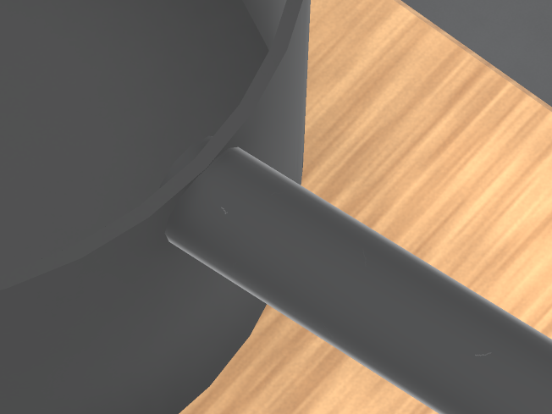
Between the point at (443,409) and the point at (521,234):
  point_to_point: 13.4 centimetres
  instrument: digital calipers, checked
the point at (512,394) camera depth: 64.7 centimetres.
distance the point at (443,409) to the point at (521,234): 13.4 centimetres.
